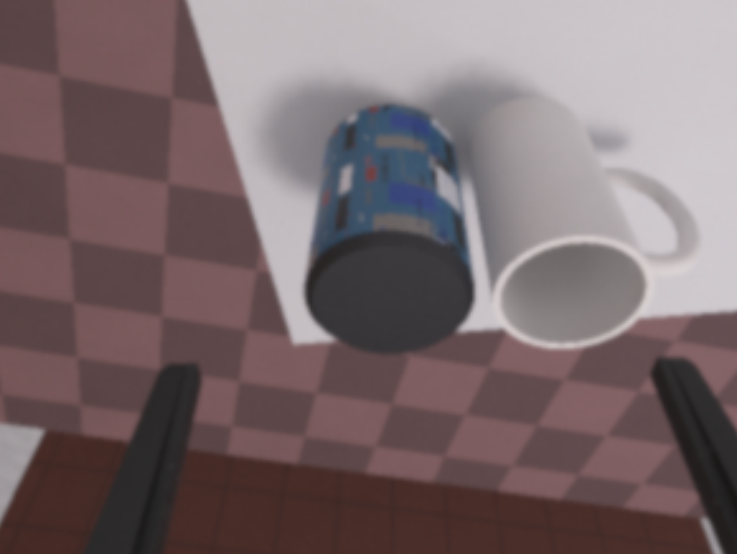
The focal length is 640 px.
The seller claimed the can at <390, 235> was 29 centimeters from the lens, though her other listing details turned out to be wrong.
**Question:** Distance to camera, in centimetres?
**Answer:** approx. 25.6 centimeters

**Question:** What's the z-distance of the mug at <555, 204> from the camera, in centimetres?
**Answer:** approx. 26.4 centimeters

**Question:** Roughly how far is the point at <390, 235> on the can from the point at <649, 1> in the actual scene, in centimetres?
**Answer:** approx. 17.4 centimeters

